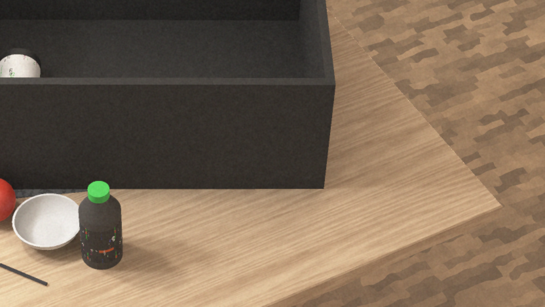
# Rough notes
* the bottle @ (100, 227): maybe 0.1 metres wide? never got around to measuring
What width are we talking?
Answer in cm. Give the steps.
Depth: about 190.7 cm
Edges: (79, 226), (121, 223)
Size in pixels = sqrt((121 - 79)^2 + (226 - 223)^2) = 42 px
Focal length: about 1360 px
True size = depth * size in pixels / focal length = 190.7 * 42 / 1360 = 5.9 cm
